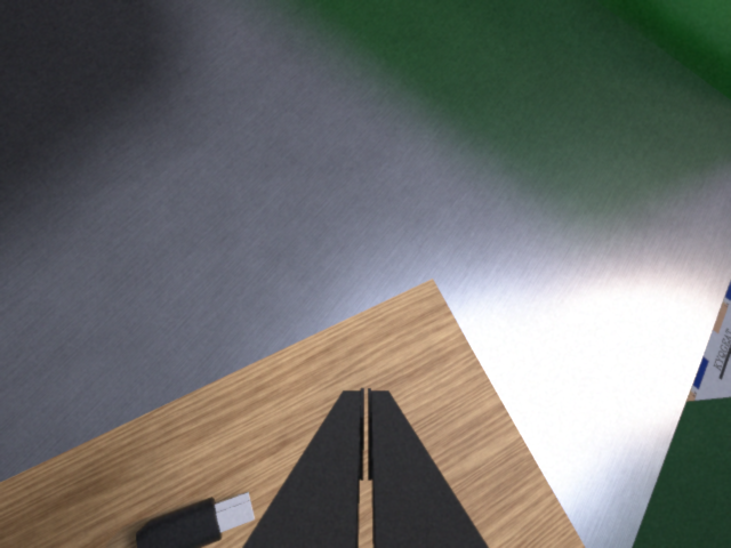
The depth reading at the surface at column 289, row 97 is 30.1 centimeters.
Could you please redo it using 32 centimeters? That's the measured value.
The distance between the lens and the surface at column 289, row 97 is 32 centimeters.
